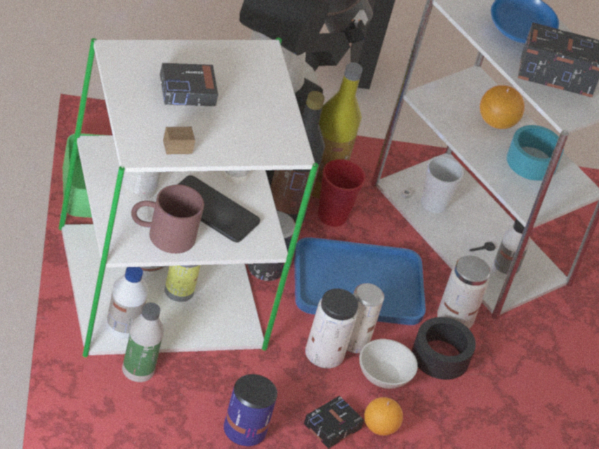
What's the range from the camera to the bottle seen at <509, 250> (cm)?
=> 431 centimetres
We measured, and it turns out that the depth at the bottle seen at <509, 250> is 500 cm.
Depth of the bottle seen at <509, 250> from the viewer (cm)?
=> 500 centimetres
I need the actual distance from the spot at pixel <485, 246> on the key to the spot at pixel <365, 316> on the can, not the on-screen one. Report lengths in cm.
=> 46 centimetres
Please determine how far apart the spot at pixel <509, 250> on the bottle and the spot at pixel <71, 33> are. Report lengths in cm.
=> 207 centimetres
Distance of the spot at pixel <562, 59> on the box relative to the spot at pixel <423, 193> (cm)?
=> 62 centimetres
